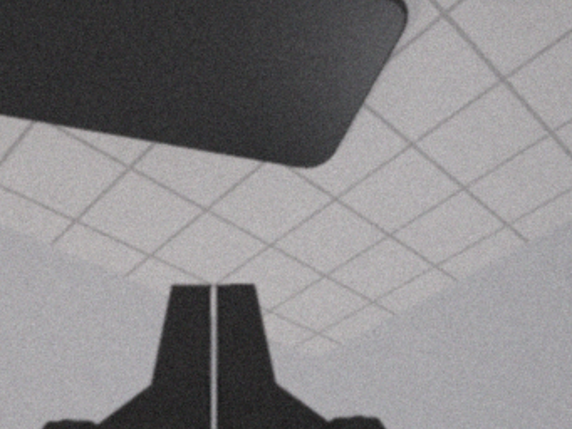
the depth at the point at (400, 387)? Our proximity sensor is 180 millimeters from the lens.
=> 409 millimeters
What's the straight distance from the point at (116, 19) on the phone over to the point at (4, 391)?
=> 274 millimeters
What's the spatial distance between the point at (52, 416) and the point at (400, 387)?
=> 238 millimeters
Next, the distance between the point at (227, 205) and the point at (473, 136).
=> 105 millimeters
